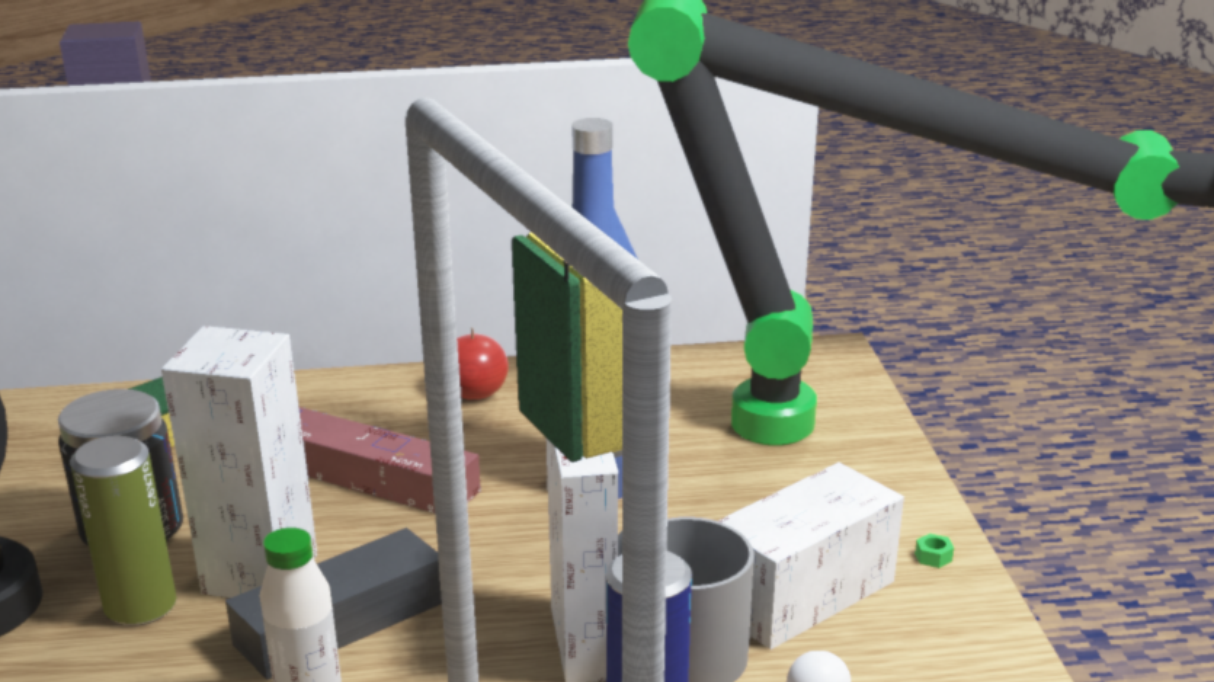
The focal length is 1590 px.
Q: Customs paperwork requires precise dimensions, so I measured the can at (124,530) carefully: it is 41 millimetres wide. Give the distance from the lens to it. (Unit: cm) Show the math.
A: Actual span = 4.1 cm (given)
Edge pixels: (88, 538), (162, 523)
Span in pixels = √((162 − 88)² + (538 − 523)²) = 76 px
Depth = focal length × actual span / span in pixels = 1590 × 4.1 / 76 = 85.8 cm
